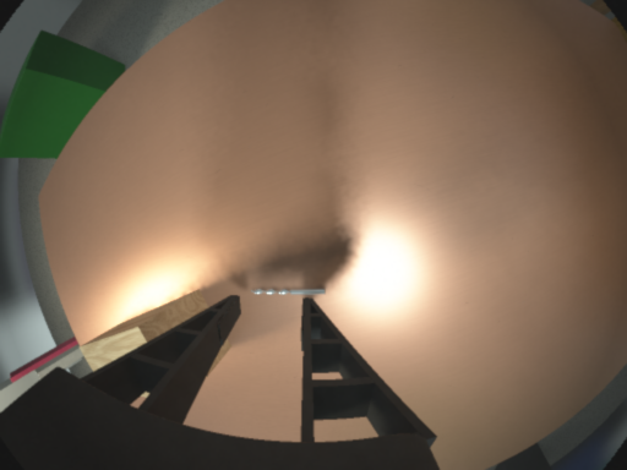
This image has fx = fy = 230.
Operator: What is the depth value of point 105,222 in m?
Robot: about 0.183 meters
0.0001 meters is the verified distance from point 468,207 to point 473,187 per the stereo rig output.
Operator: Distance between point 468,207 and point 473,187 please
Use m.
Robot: It looks closer to 0.014 meters, so I'd double-check that 0.0001 meters.
